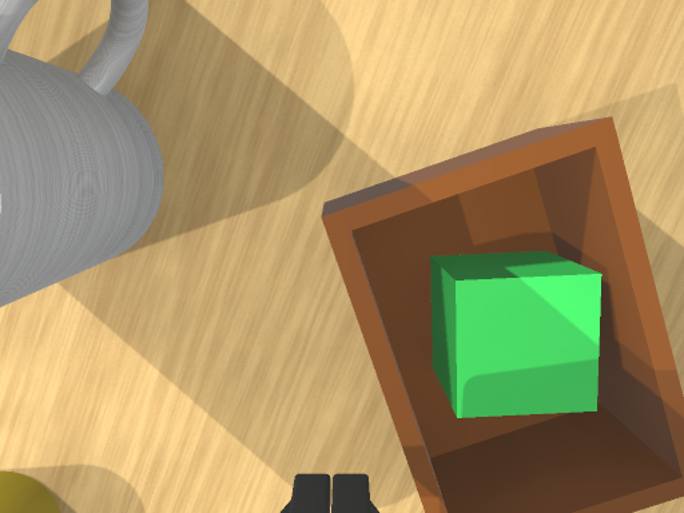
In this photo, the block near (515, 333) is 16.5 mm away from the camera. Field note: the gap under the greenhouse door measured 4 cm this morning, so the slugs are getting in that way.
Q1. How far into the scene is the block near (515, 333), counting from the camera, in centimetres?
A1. I think there's been a mix-up: it looks like 16.5 cm, not 16.5 mm.

